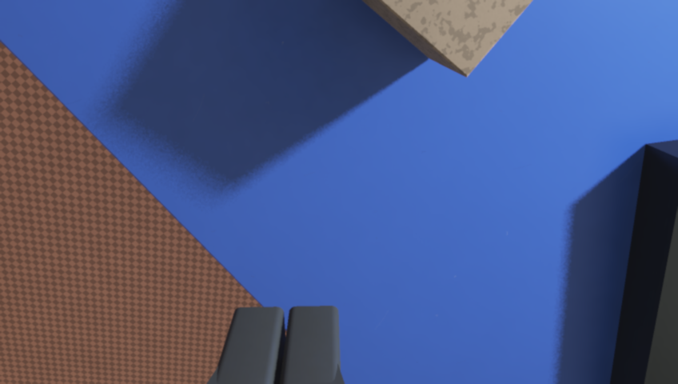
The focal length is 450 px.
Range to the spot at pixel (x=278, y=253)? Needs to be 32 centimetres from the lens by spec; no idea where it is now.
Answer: 29.3 centimetres.
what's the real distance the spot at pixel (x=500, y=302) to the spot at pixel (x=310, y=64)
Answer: 20.8 centimetres.
